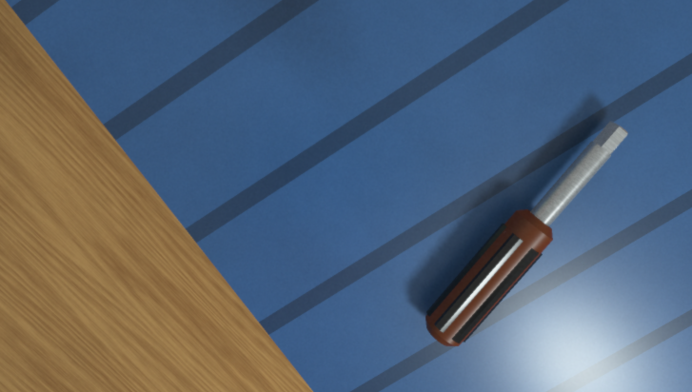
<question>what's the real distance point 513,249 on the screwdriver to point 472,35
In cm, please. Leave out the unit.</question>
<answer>8.1</answer>
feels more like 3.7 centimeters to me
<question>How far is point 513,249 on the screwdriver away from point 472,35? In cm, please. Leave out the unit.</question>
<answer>8.1</answer>
